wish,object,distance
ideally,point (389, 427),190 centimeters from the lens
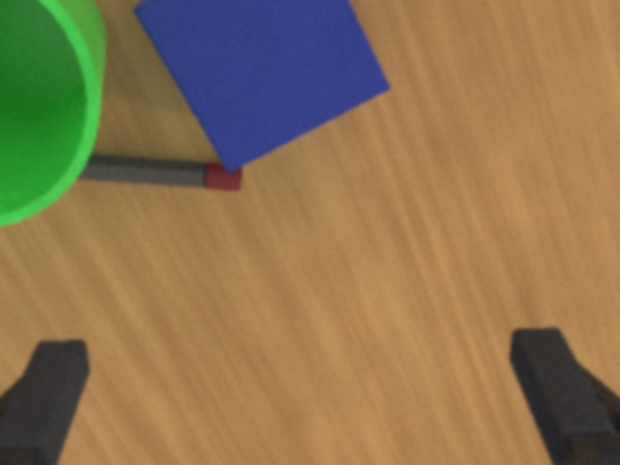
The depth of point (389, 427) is 35.3 centimeters.
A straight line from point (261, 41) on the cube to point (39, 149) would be 7.5 centimeters long.
